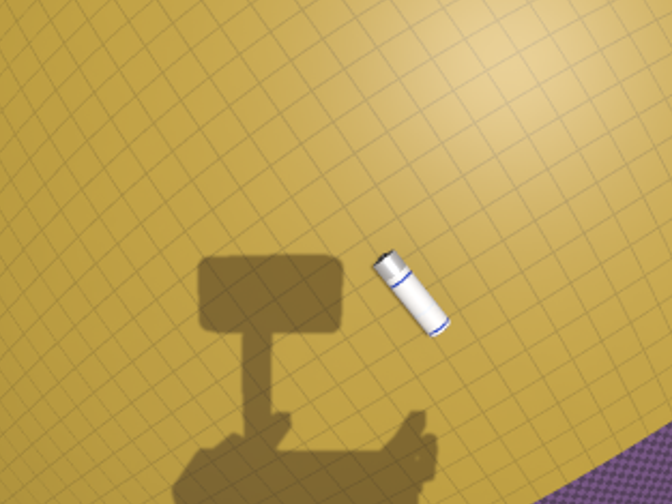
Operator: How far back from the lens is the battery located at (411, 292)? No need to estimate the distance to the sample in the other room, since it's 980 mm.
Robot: About 287 mm
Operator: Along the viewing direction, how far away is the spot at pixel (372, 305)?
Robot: About 305 mm
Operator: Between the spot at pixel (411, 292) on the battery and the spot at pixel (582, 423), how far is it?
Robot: About 137 mm
